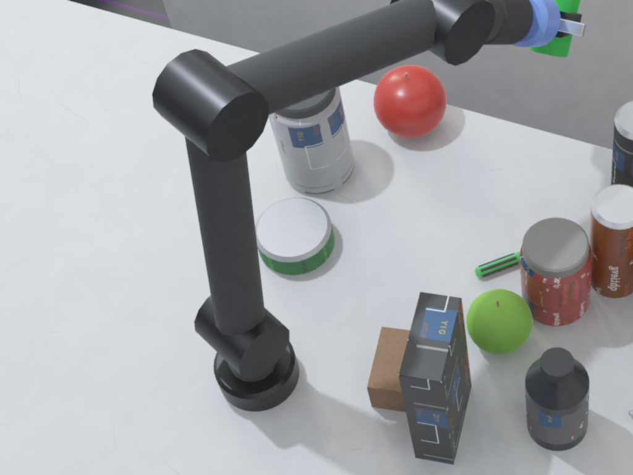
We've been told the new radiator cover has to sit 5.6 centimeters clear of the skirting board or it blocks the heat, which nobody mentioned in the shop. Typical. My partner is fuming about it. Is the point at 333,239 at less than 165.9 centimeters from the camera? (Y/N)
Y.
